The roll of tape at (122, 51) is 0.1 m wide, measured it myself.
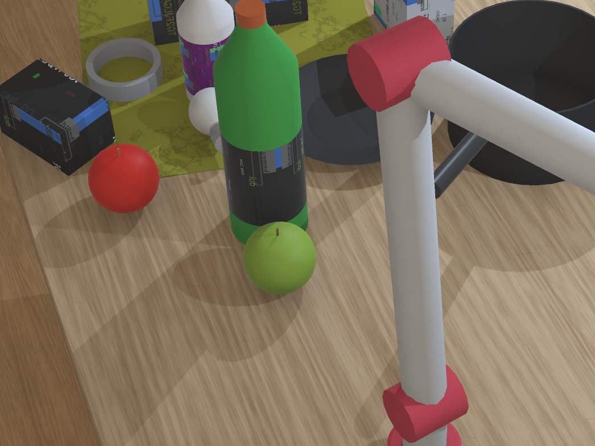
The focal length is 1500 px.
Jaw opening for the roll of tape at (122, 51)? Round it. Width-wise, the roll of tape at (122, 51) comes in at 0.1 m.
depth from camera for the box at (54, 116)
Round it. Seen from the camera, the box at (54, 116) lies at a depth of 1.9 m.
